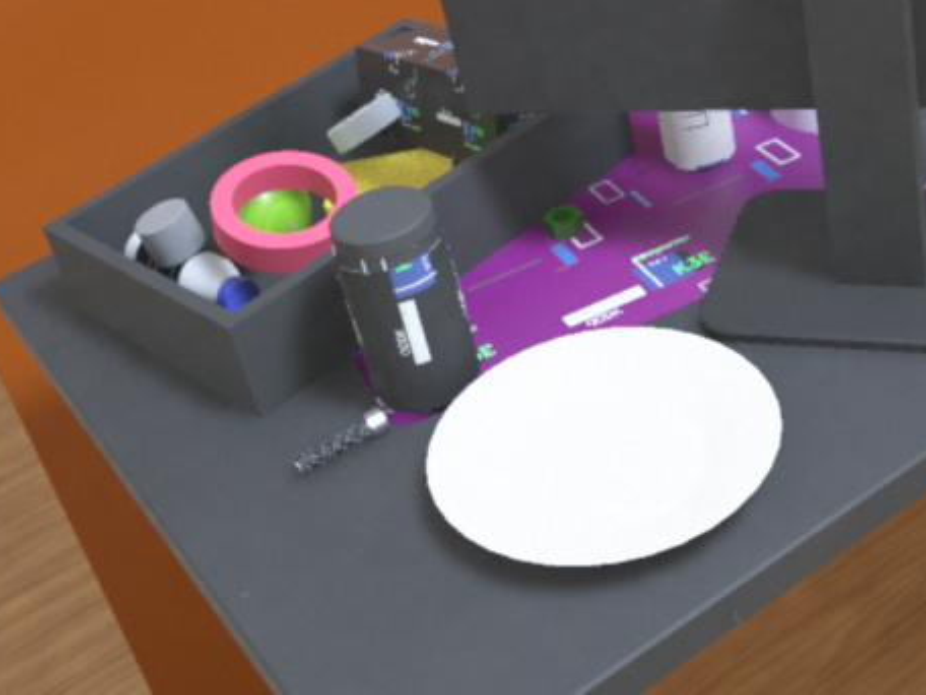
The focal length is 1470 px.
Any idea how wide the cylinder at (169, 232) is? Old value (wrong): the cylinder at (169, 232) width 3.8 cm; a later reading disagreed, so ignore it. 4.1 cm
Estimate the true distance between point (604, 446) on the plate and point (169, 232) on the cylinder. 37.7 cm
